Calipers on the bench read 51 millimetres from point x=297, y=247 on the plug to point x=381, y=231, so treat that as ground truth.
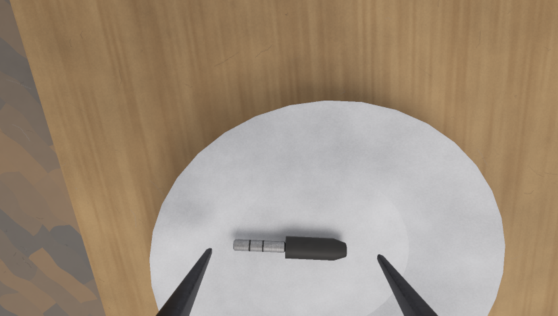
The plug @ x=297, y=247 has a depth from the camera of 150 millimetres.
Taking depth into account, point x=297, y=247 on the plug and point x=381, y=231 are 51 millimetres apart.
